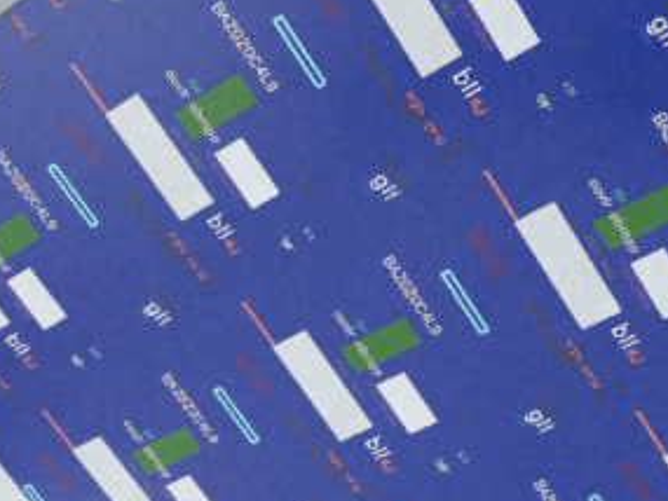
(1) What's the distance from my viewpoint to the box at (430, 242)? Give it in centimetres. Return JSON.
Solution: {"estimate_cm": 19.6}
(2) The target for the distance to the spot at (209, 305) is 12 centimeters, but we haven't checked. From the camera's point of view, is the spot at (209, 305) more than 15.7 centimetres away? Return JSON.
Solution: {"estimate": true}
